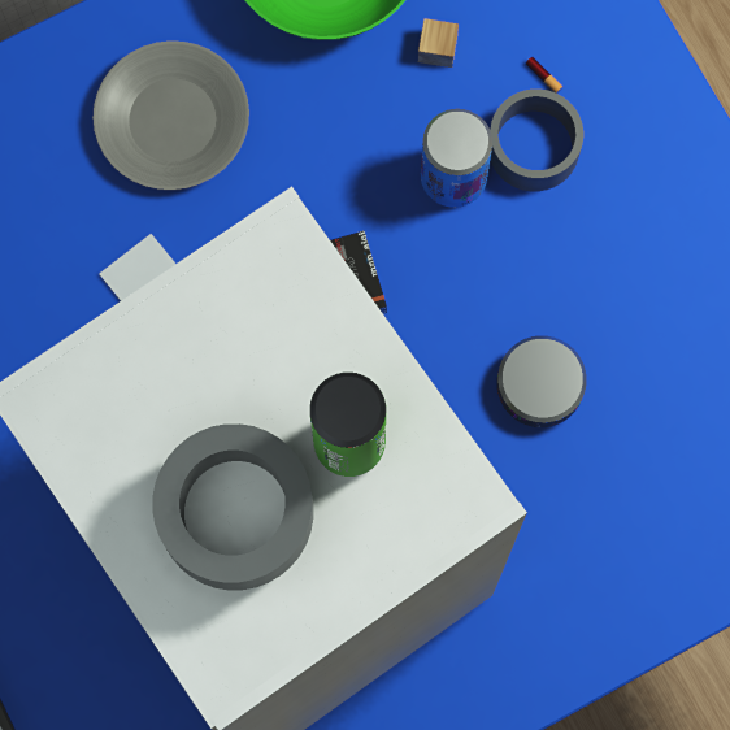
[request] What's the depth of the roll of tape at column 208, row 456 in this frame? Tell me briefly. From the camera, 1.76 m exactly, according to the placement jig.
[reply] 1.76 m.
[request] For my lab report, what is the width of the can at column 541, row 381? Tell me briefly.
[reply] 0.08 m wide.
